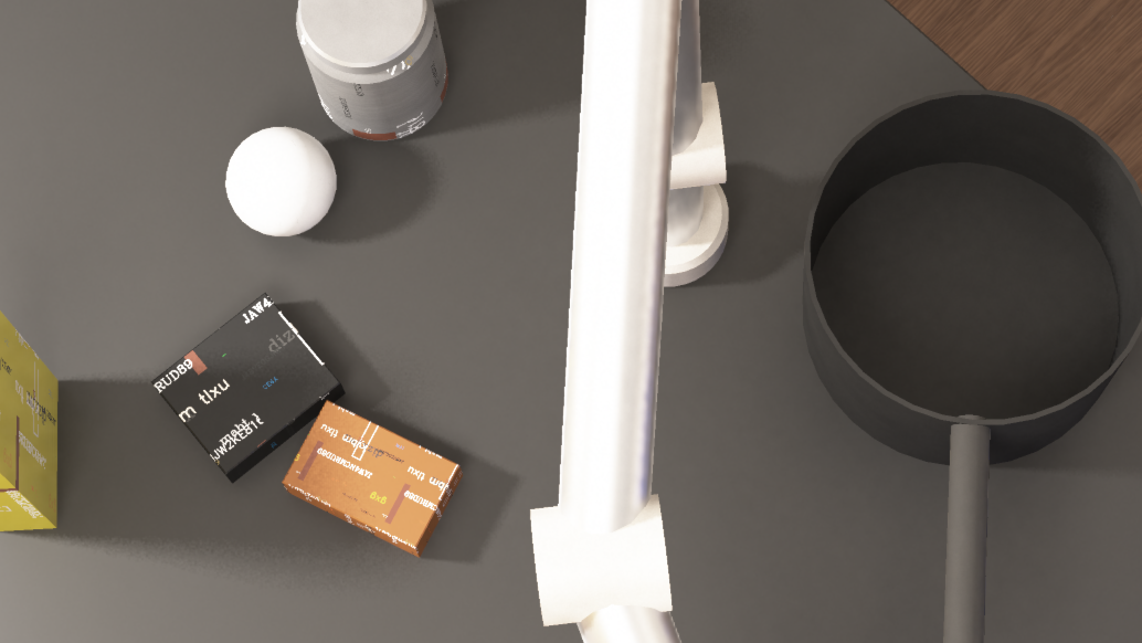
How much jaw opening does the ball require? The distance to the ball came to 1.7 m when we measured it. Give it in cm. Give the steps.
Depth = 170.0 cm (as stated)
Opposite edges: (226, 181), (336, 181)
Size in pixels = 336 − 226 = 110 px
Focal length ≈ 2840 px
True size = depth × size in pixels / focal length = 170.0 × 110 / 2840 = 6.6 cm
